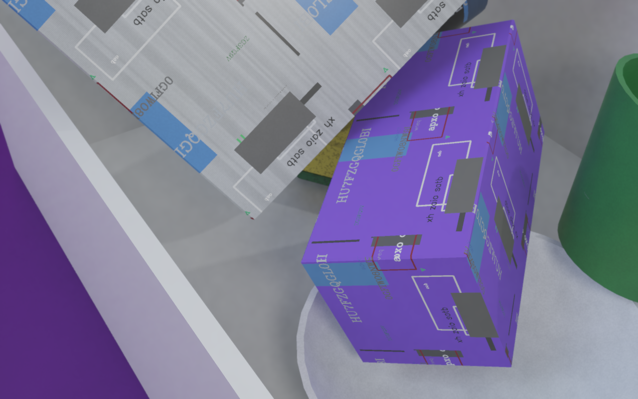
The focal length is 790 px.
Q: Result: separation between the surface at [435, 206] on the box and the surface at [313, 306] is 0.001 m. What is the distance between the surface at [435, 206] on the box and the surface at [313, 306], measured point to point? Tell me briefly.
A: That 0.001 m doesn't fit this picture. I'd estimate 0.087 m.
